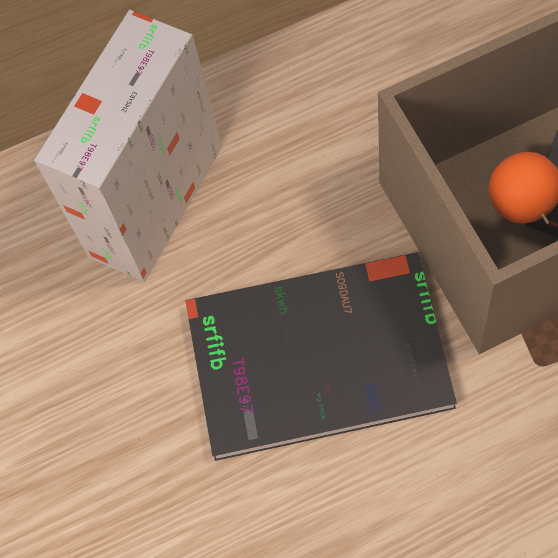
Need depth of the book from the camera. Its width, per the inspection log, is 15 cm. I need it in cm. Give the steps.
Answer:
True span = 15.0 cm (as stated)
Edges: (302, 276), (335, 434)
Apparent span = √((335 - 302)² + (434 - 276)²) = 161 px
Focal length ≈ 1240 px
Distance = focal length · true span / apparent span = 1240 · 15.0 / 161 = 115.5 cm
